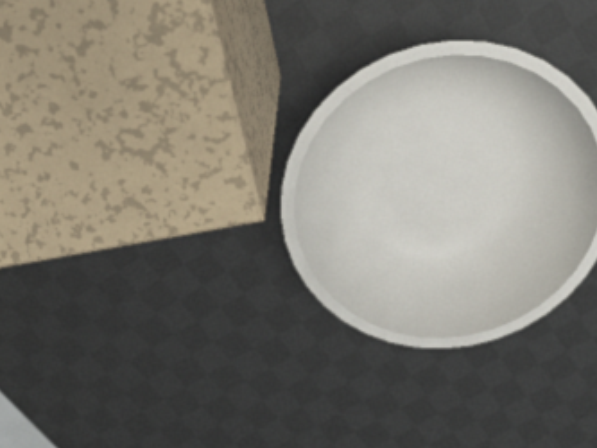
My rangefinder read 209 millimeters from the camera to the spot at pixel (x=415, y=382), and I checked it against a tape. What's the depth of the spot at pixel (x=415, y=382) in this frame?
209 millimeters
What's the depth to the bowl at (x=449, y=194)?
approximately 185 millimeters
